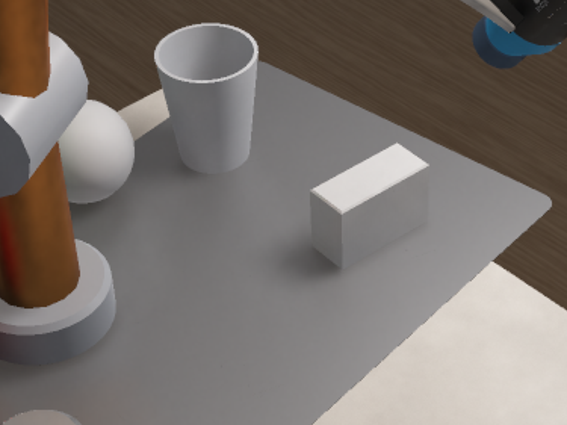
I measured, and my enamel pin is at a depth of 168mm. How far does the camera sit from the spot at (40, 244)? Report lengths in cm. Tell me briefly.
Around 102.2 cm.
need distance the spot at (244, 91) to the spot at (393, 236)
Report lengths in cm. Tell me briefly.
That's roughly 14.8 cm.
